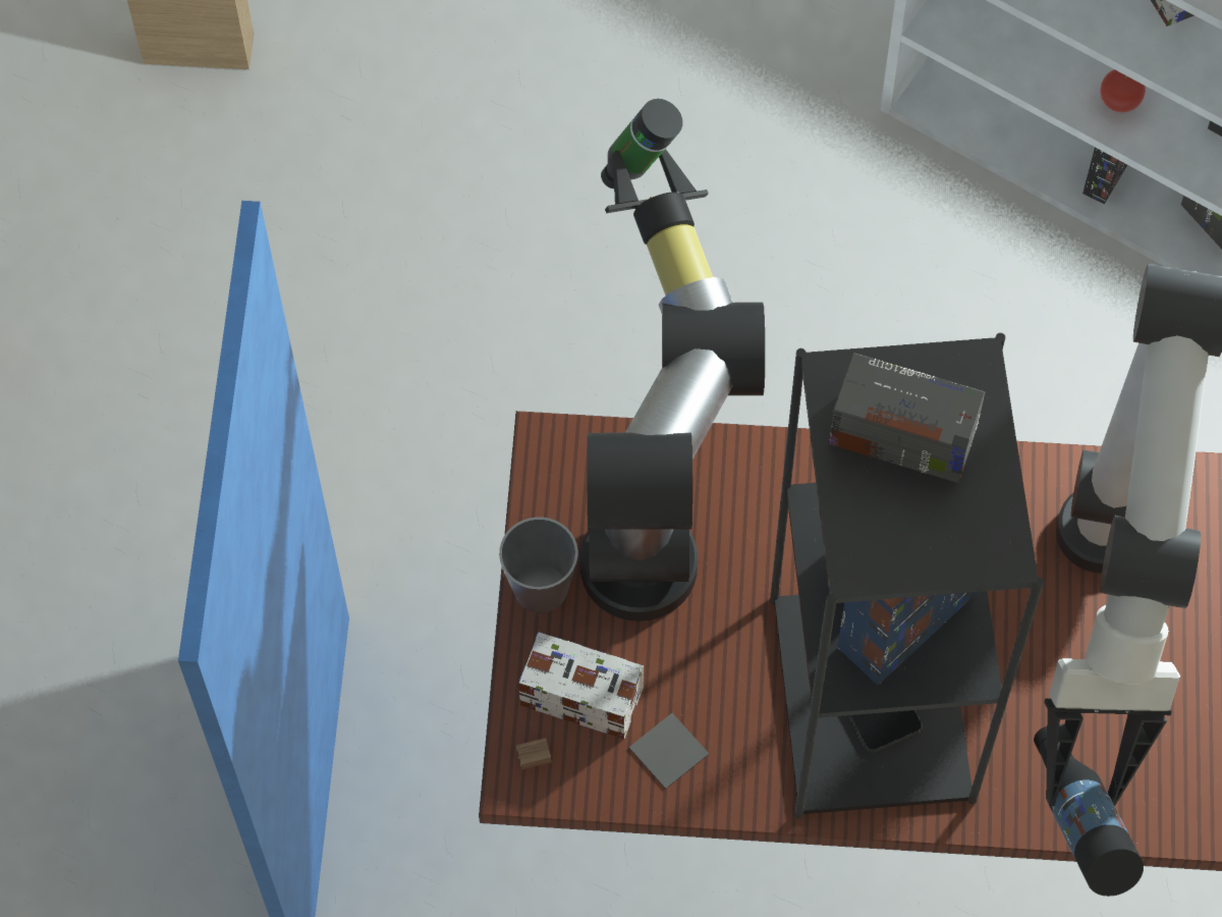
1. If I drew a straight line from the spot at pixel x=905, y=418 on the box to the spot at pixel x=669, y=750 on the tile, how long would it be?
0.74 m
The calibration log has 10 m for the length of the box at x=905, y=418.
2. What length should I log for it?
It looks closer to 0.13 m, so I'd double-check that 10 m.
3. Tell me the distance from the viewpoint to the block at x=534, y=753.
3.52 m
